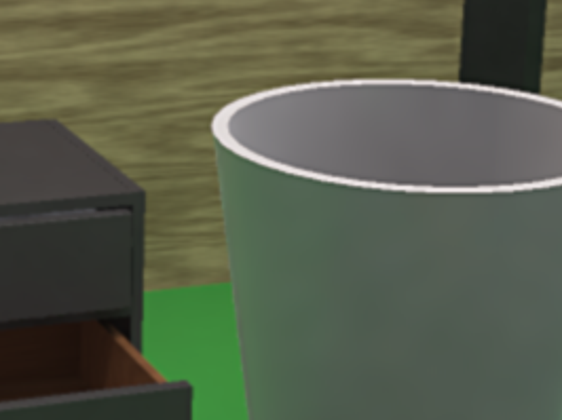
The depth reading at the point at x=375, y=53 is 290 cm.
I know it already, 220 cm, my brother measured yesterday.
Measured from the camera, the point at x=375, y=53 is 220 cm away.
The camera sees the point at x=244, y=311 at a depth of 35 cm.
